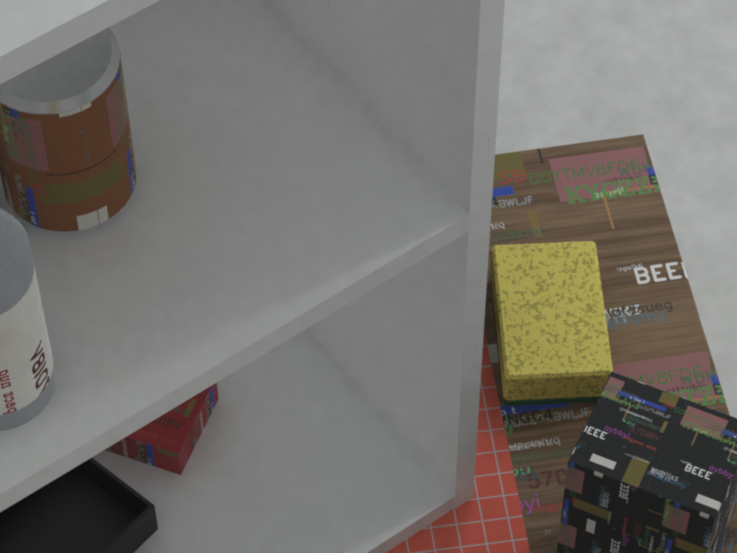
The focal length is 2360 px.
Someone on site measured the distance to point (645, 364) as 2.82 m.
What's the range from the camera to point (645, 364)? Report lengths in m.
2.82

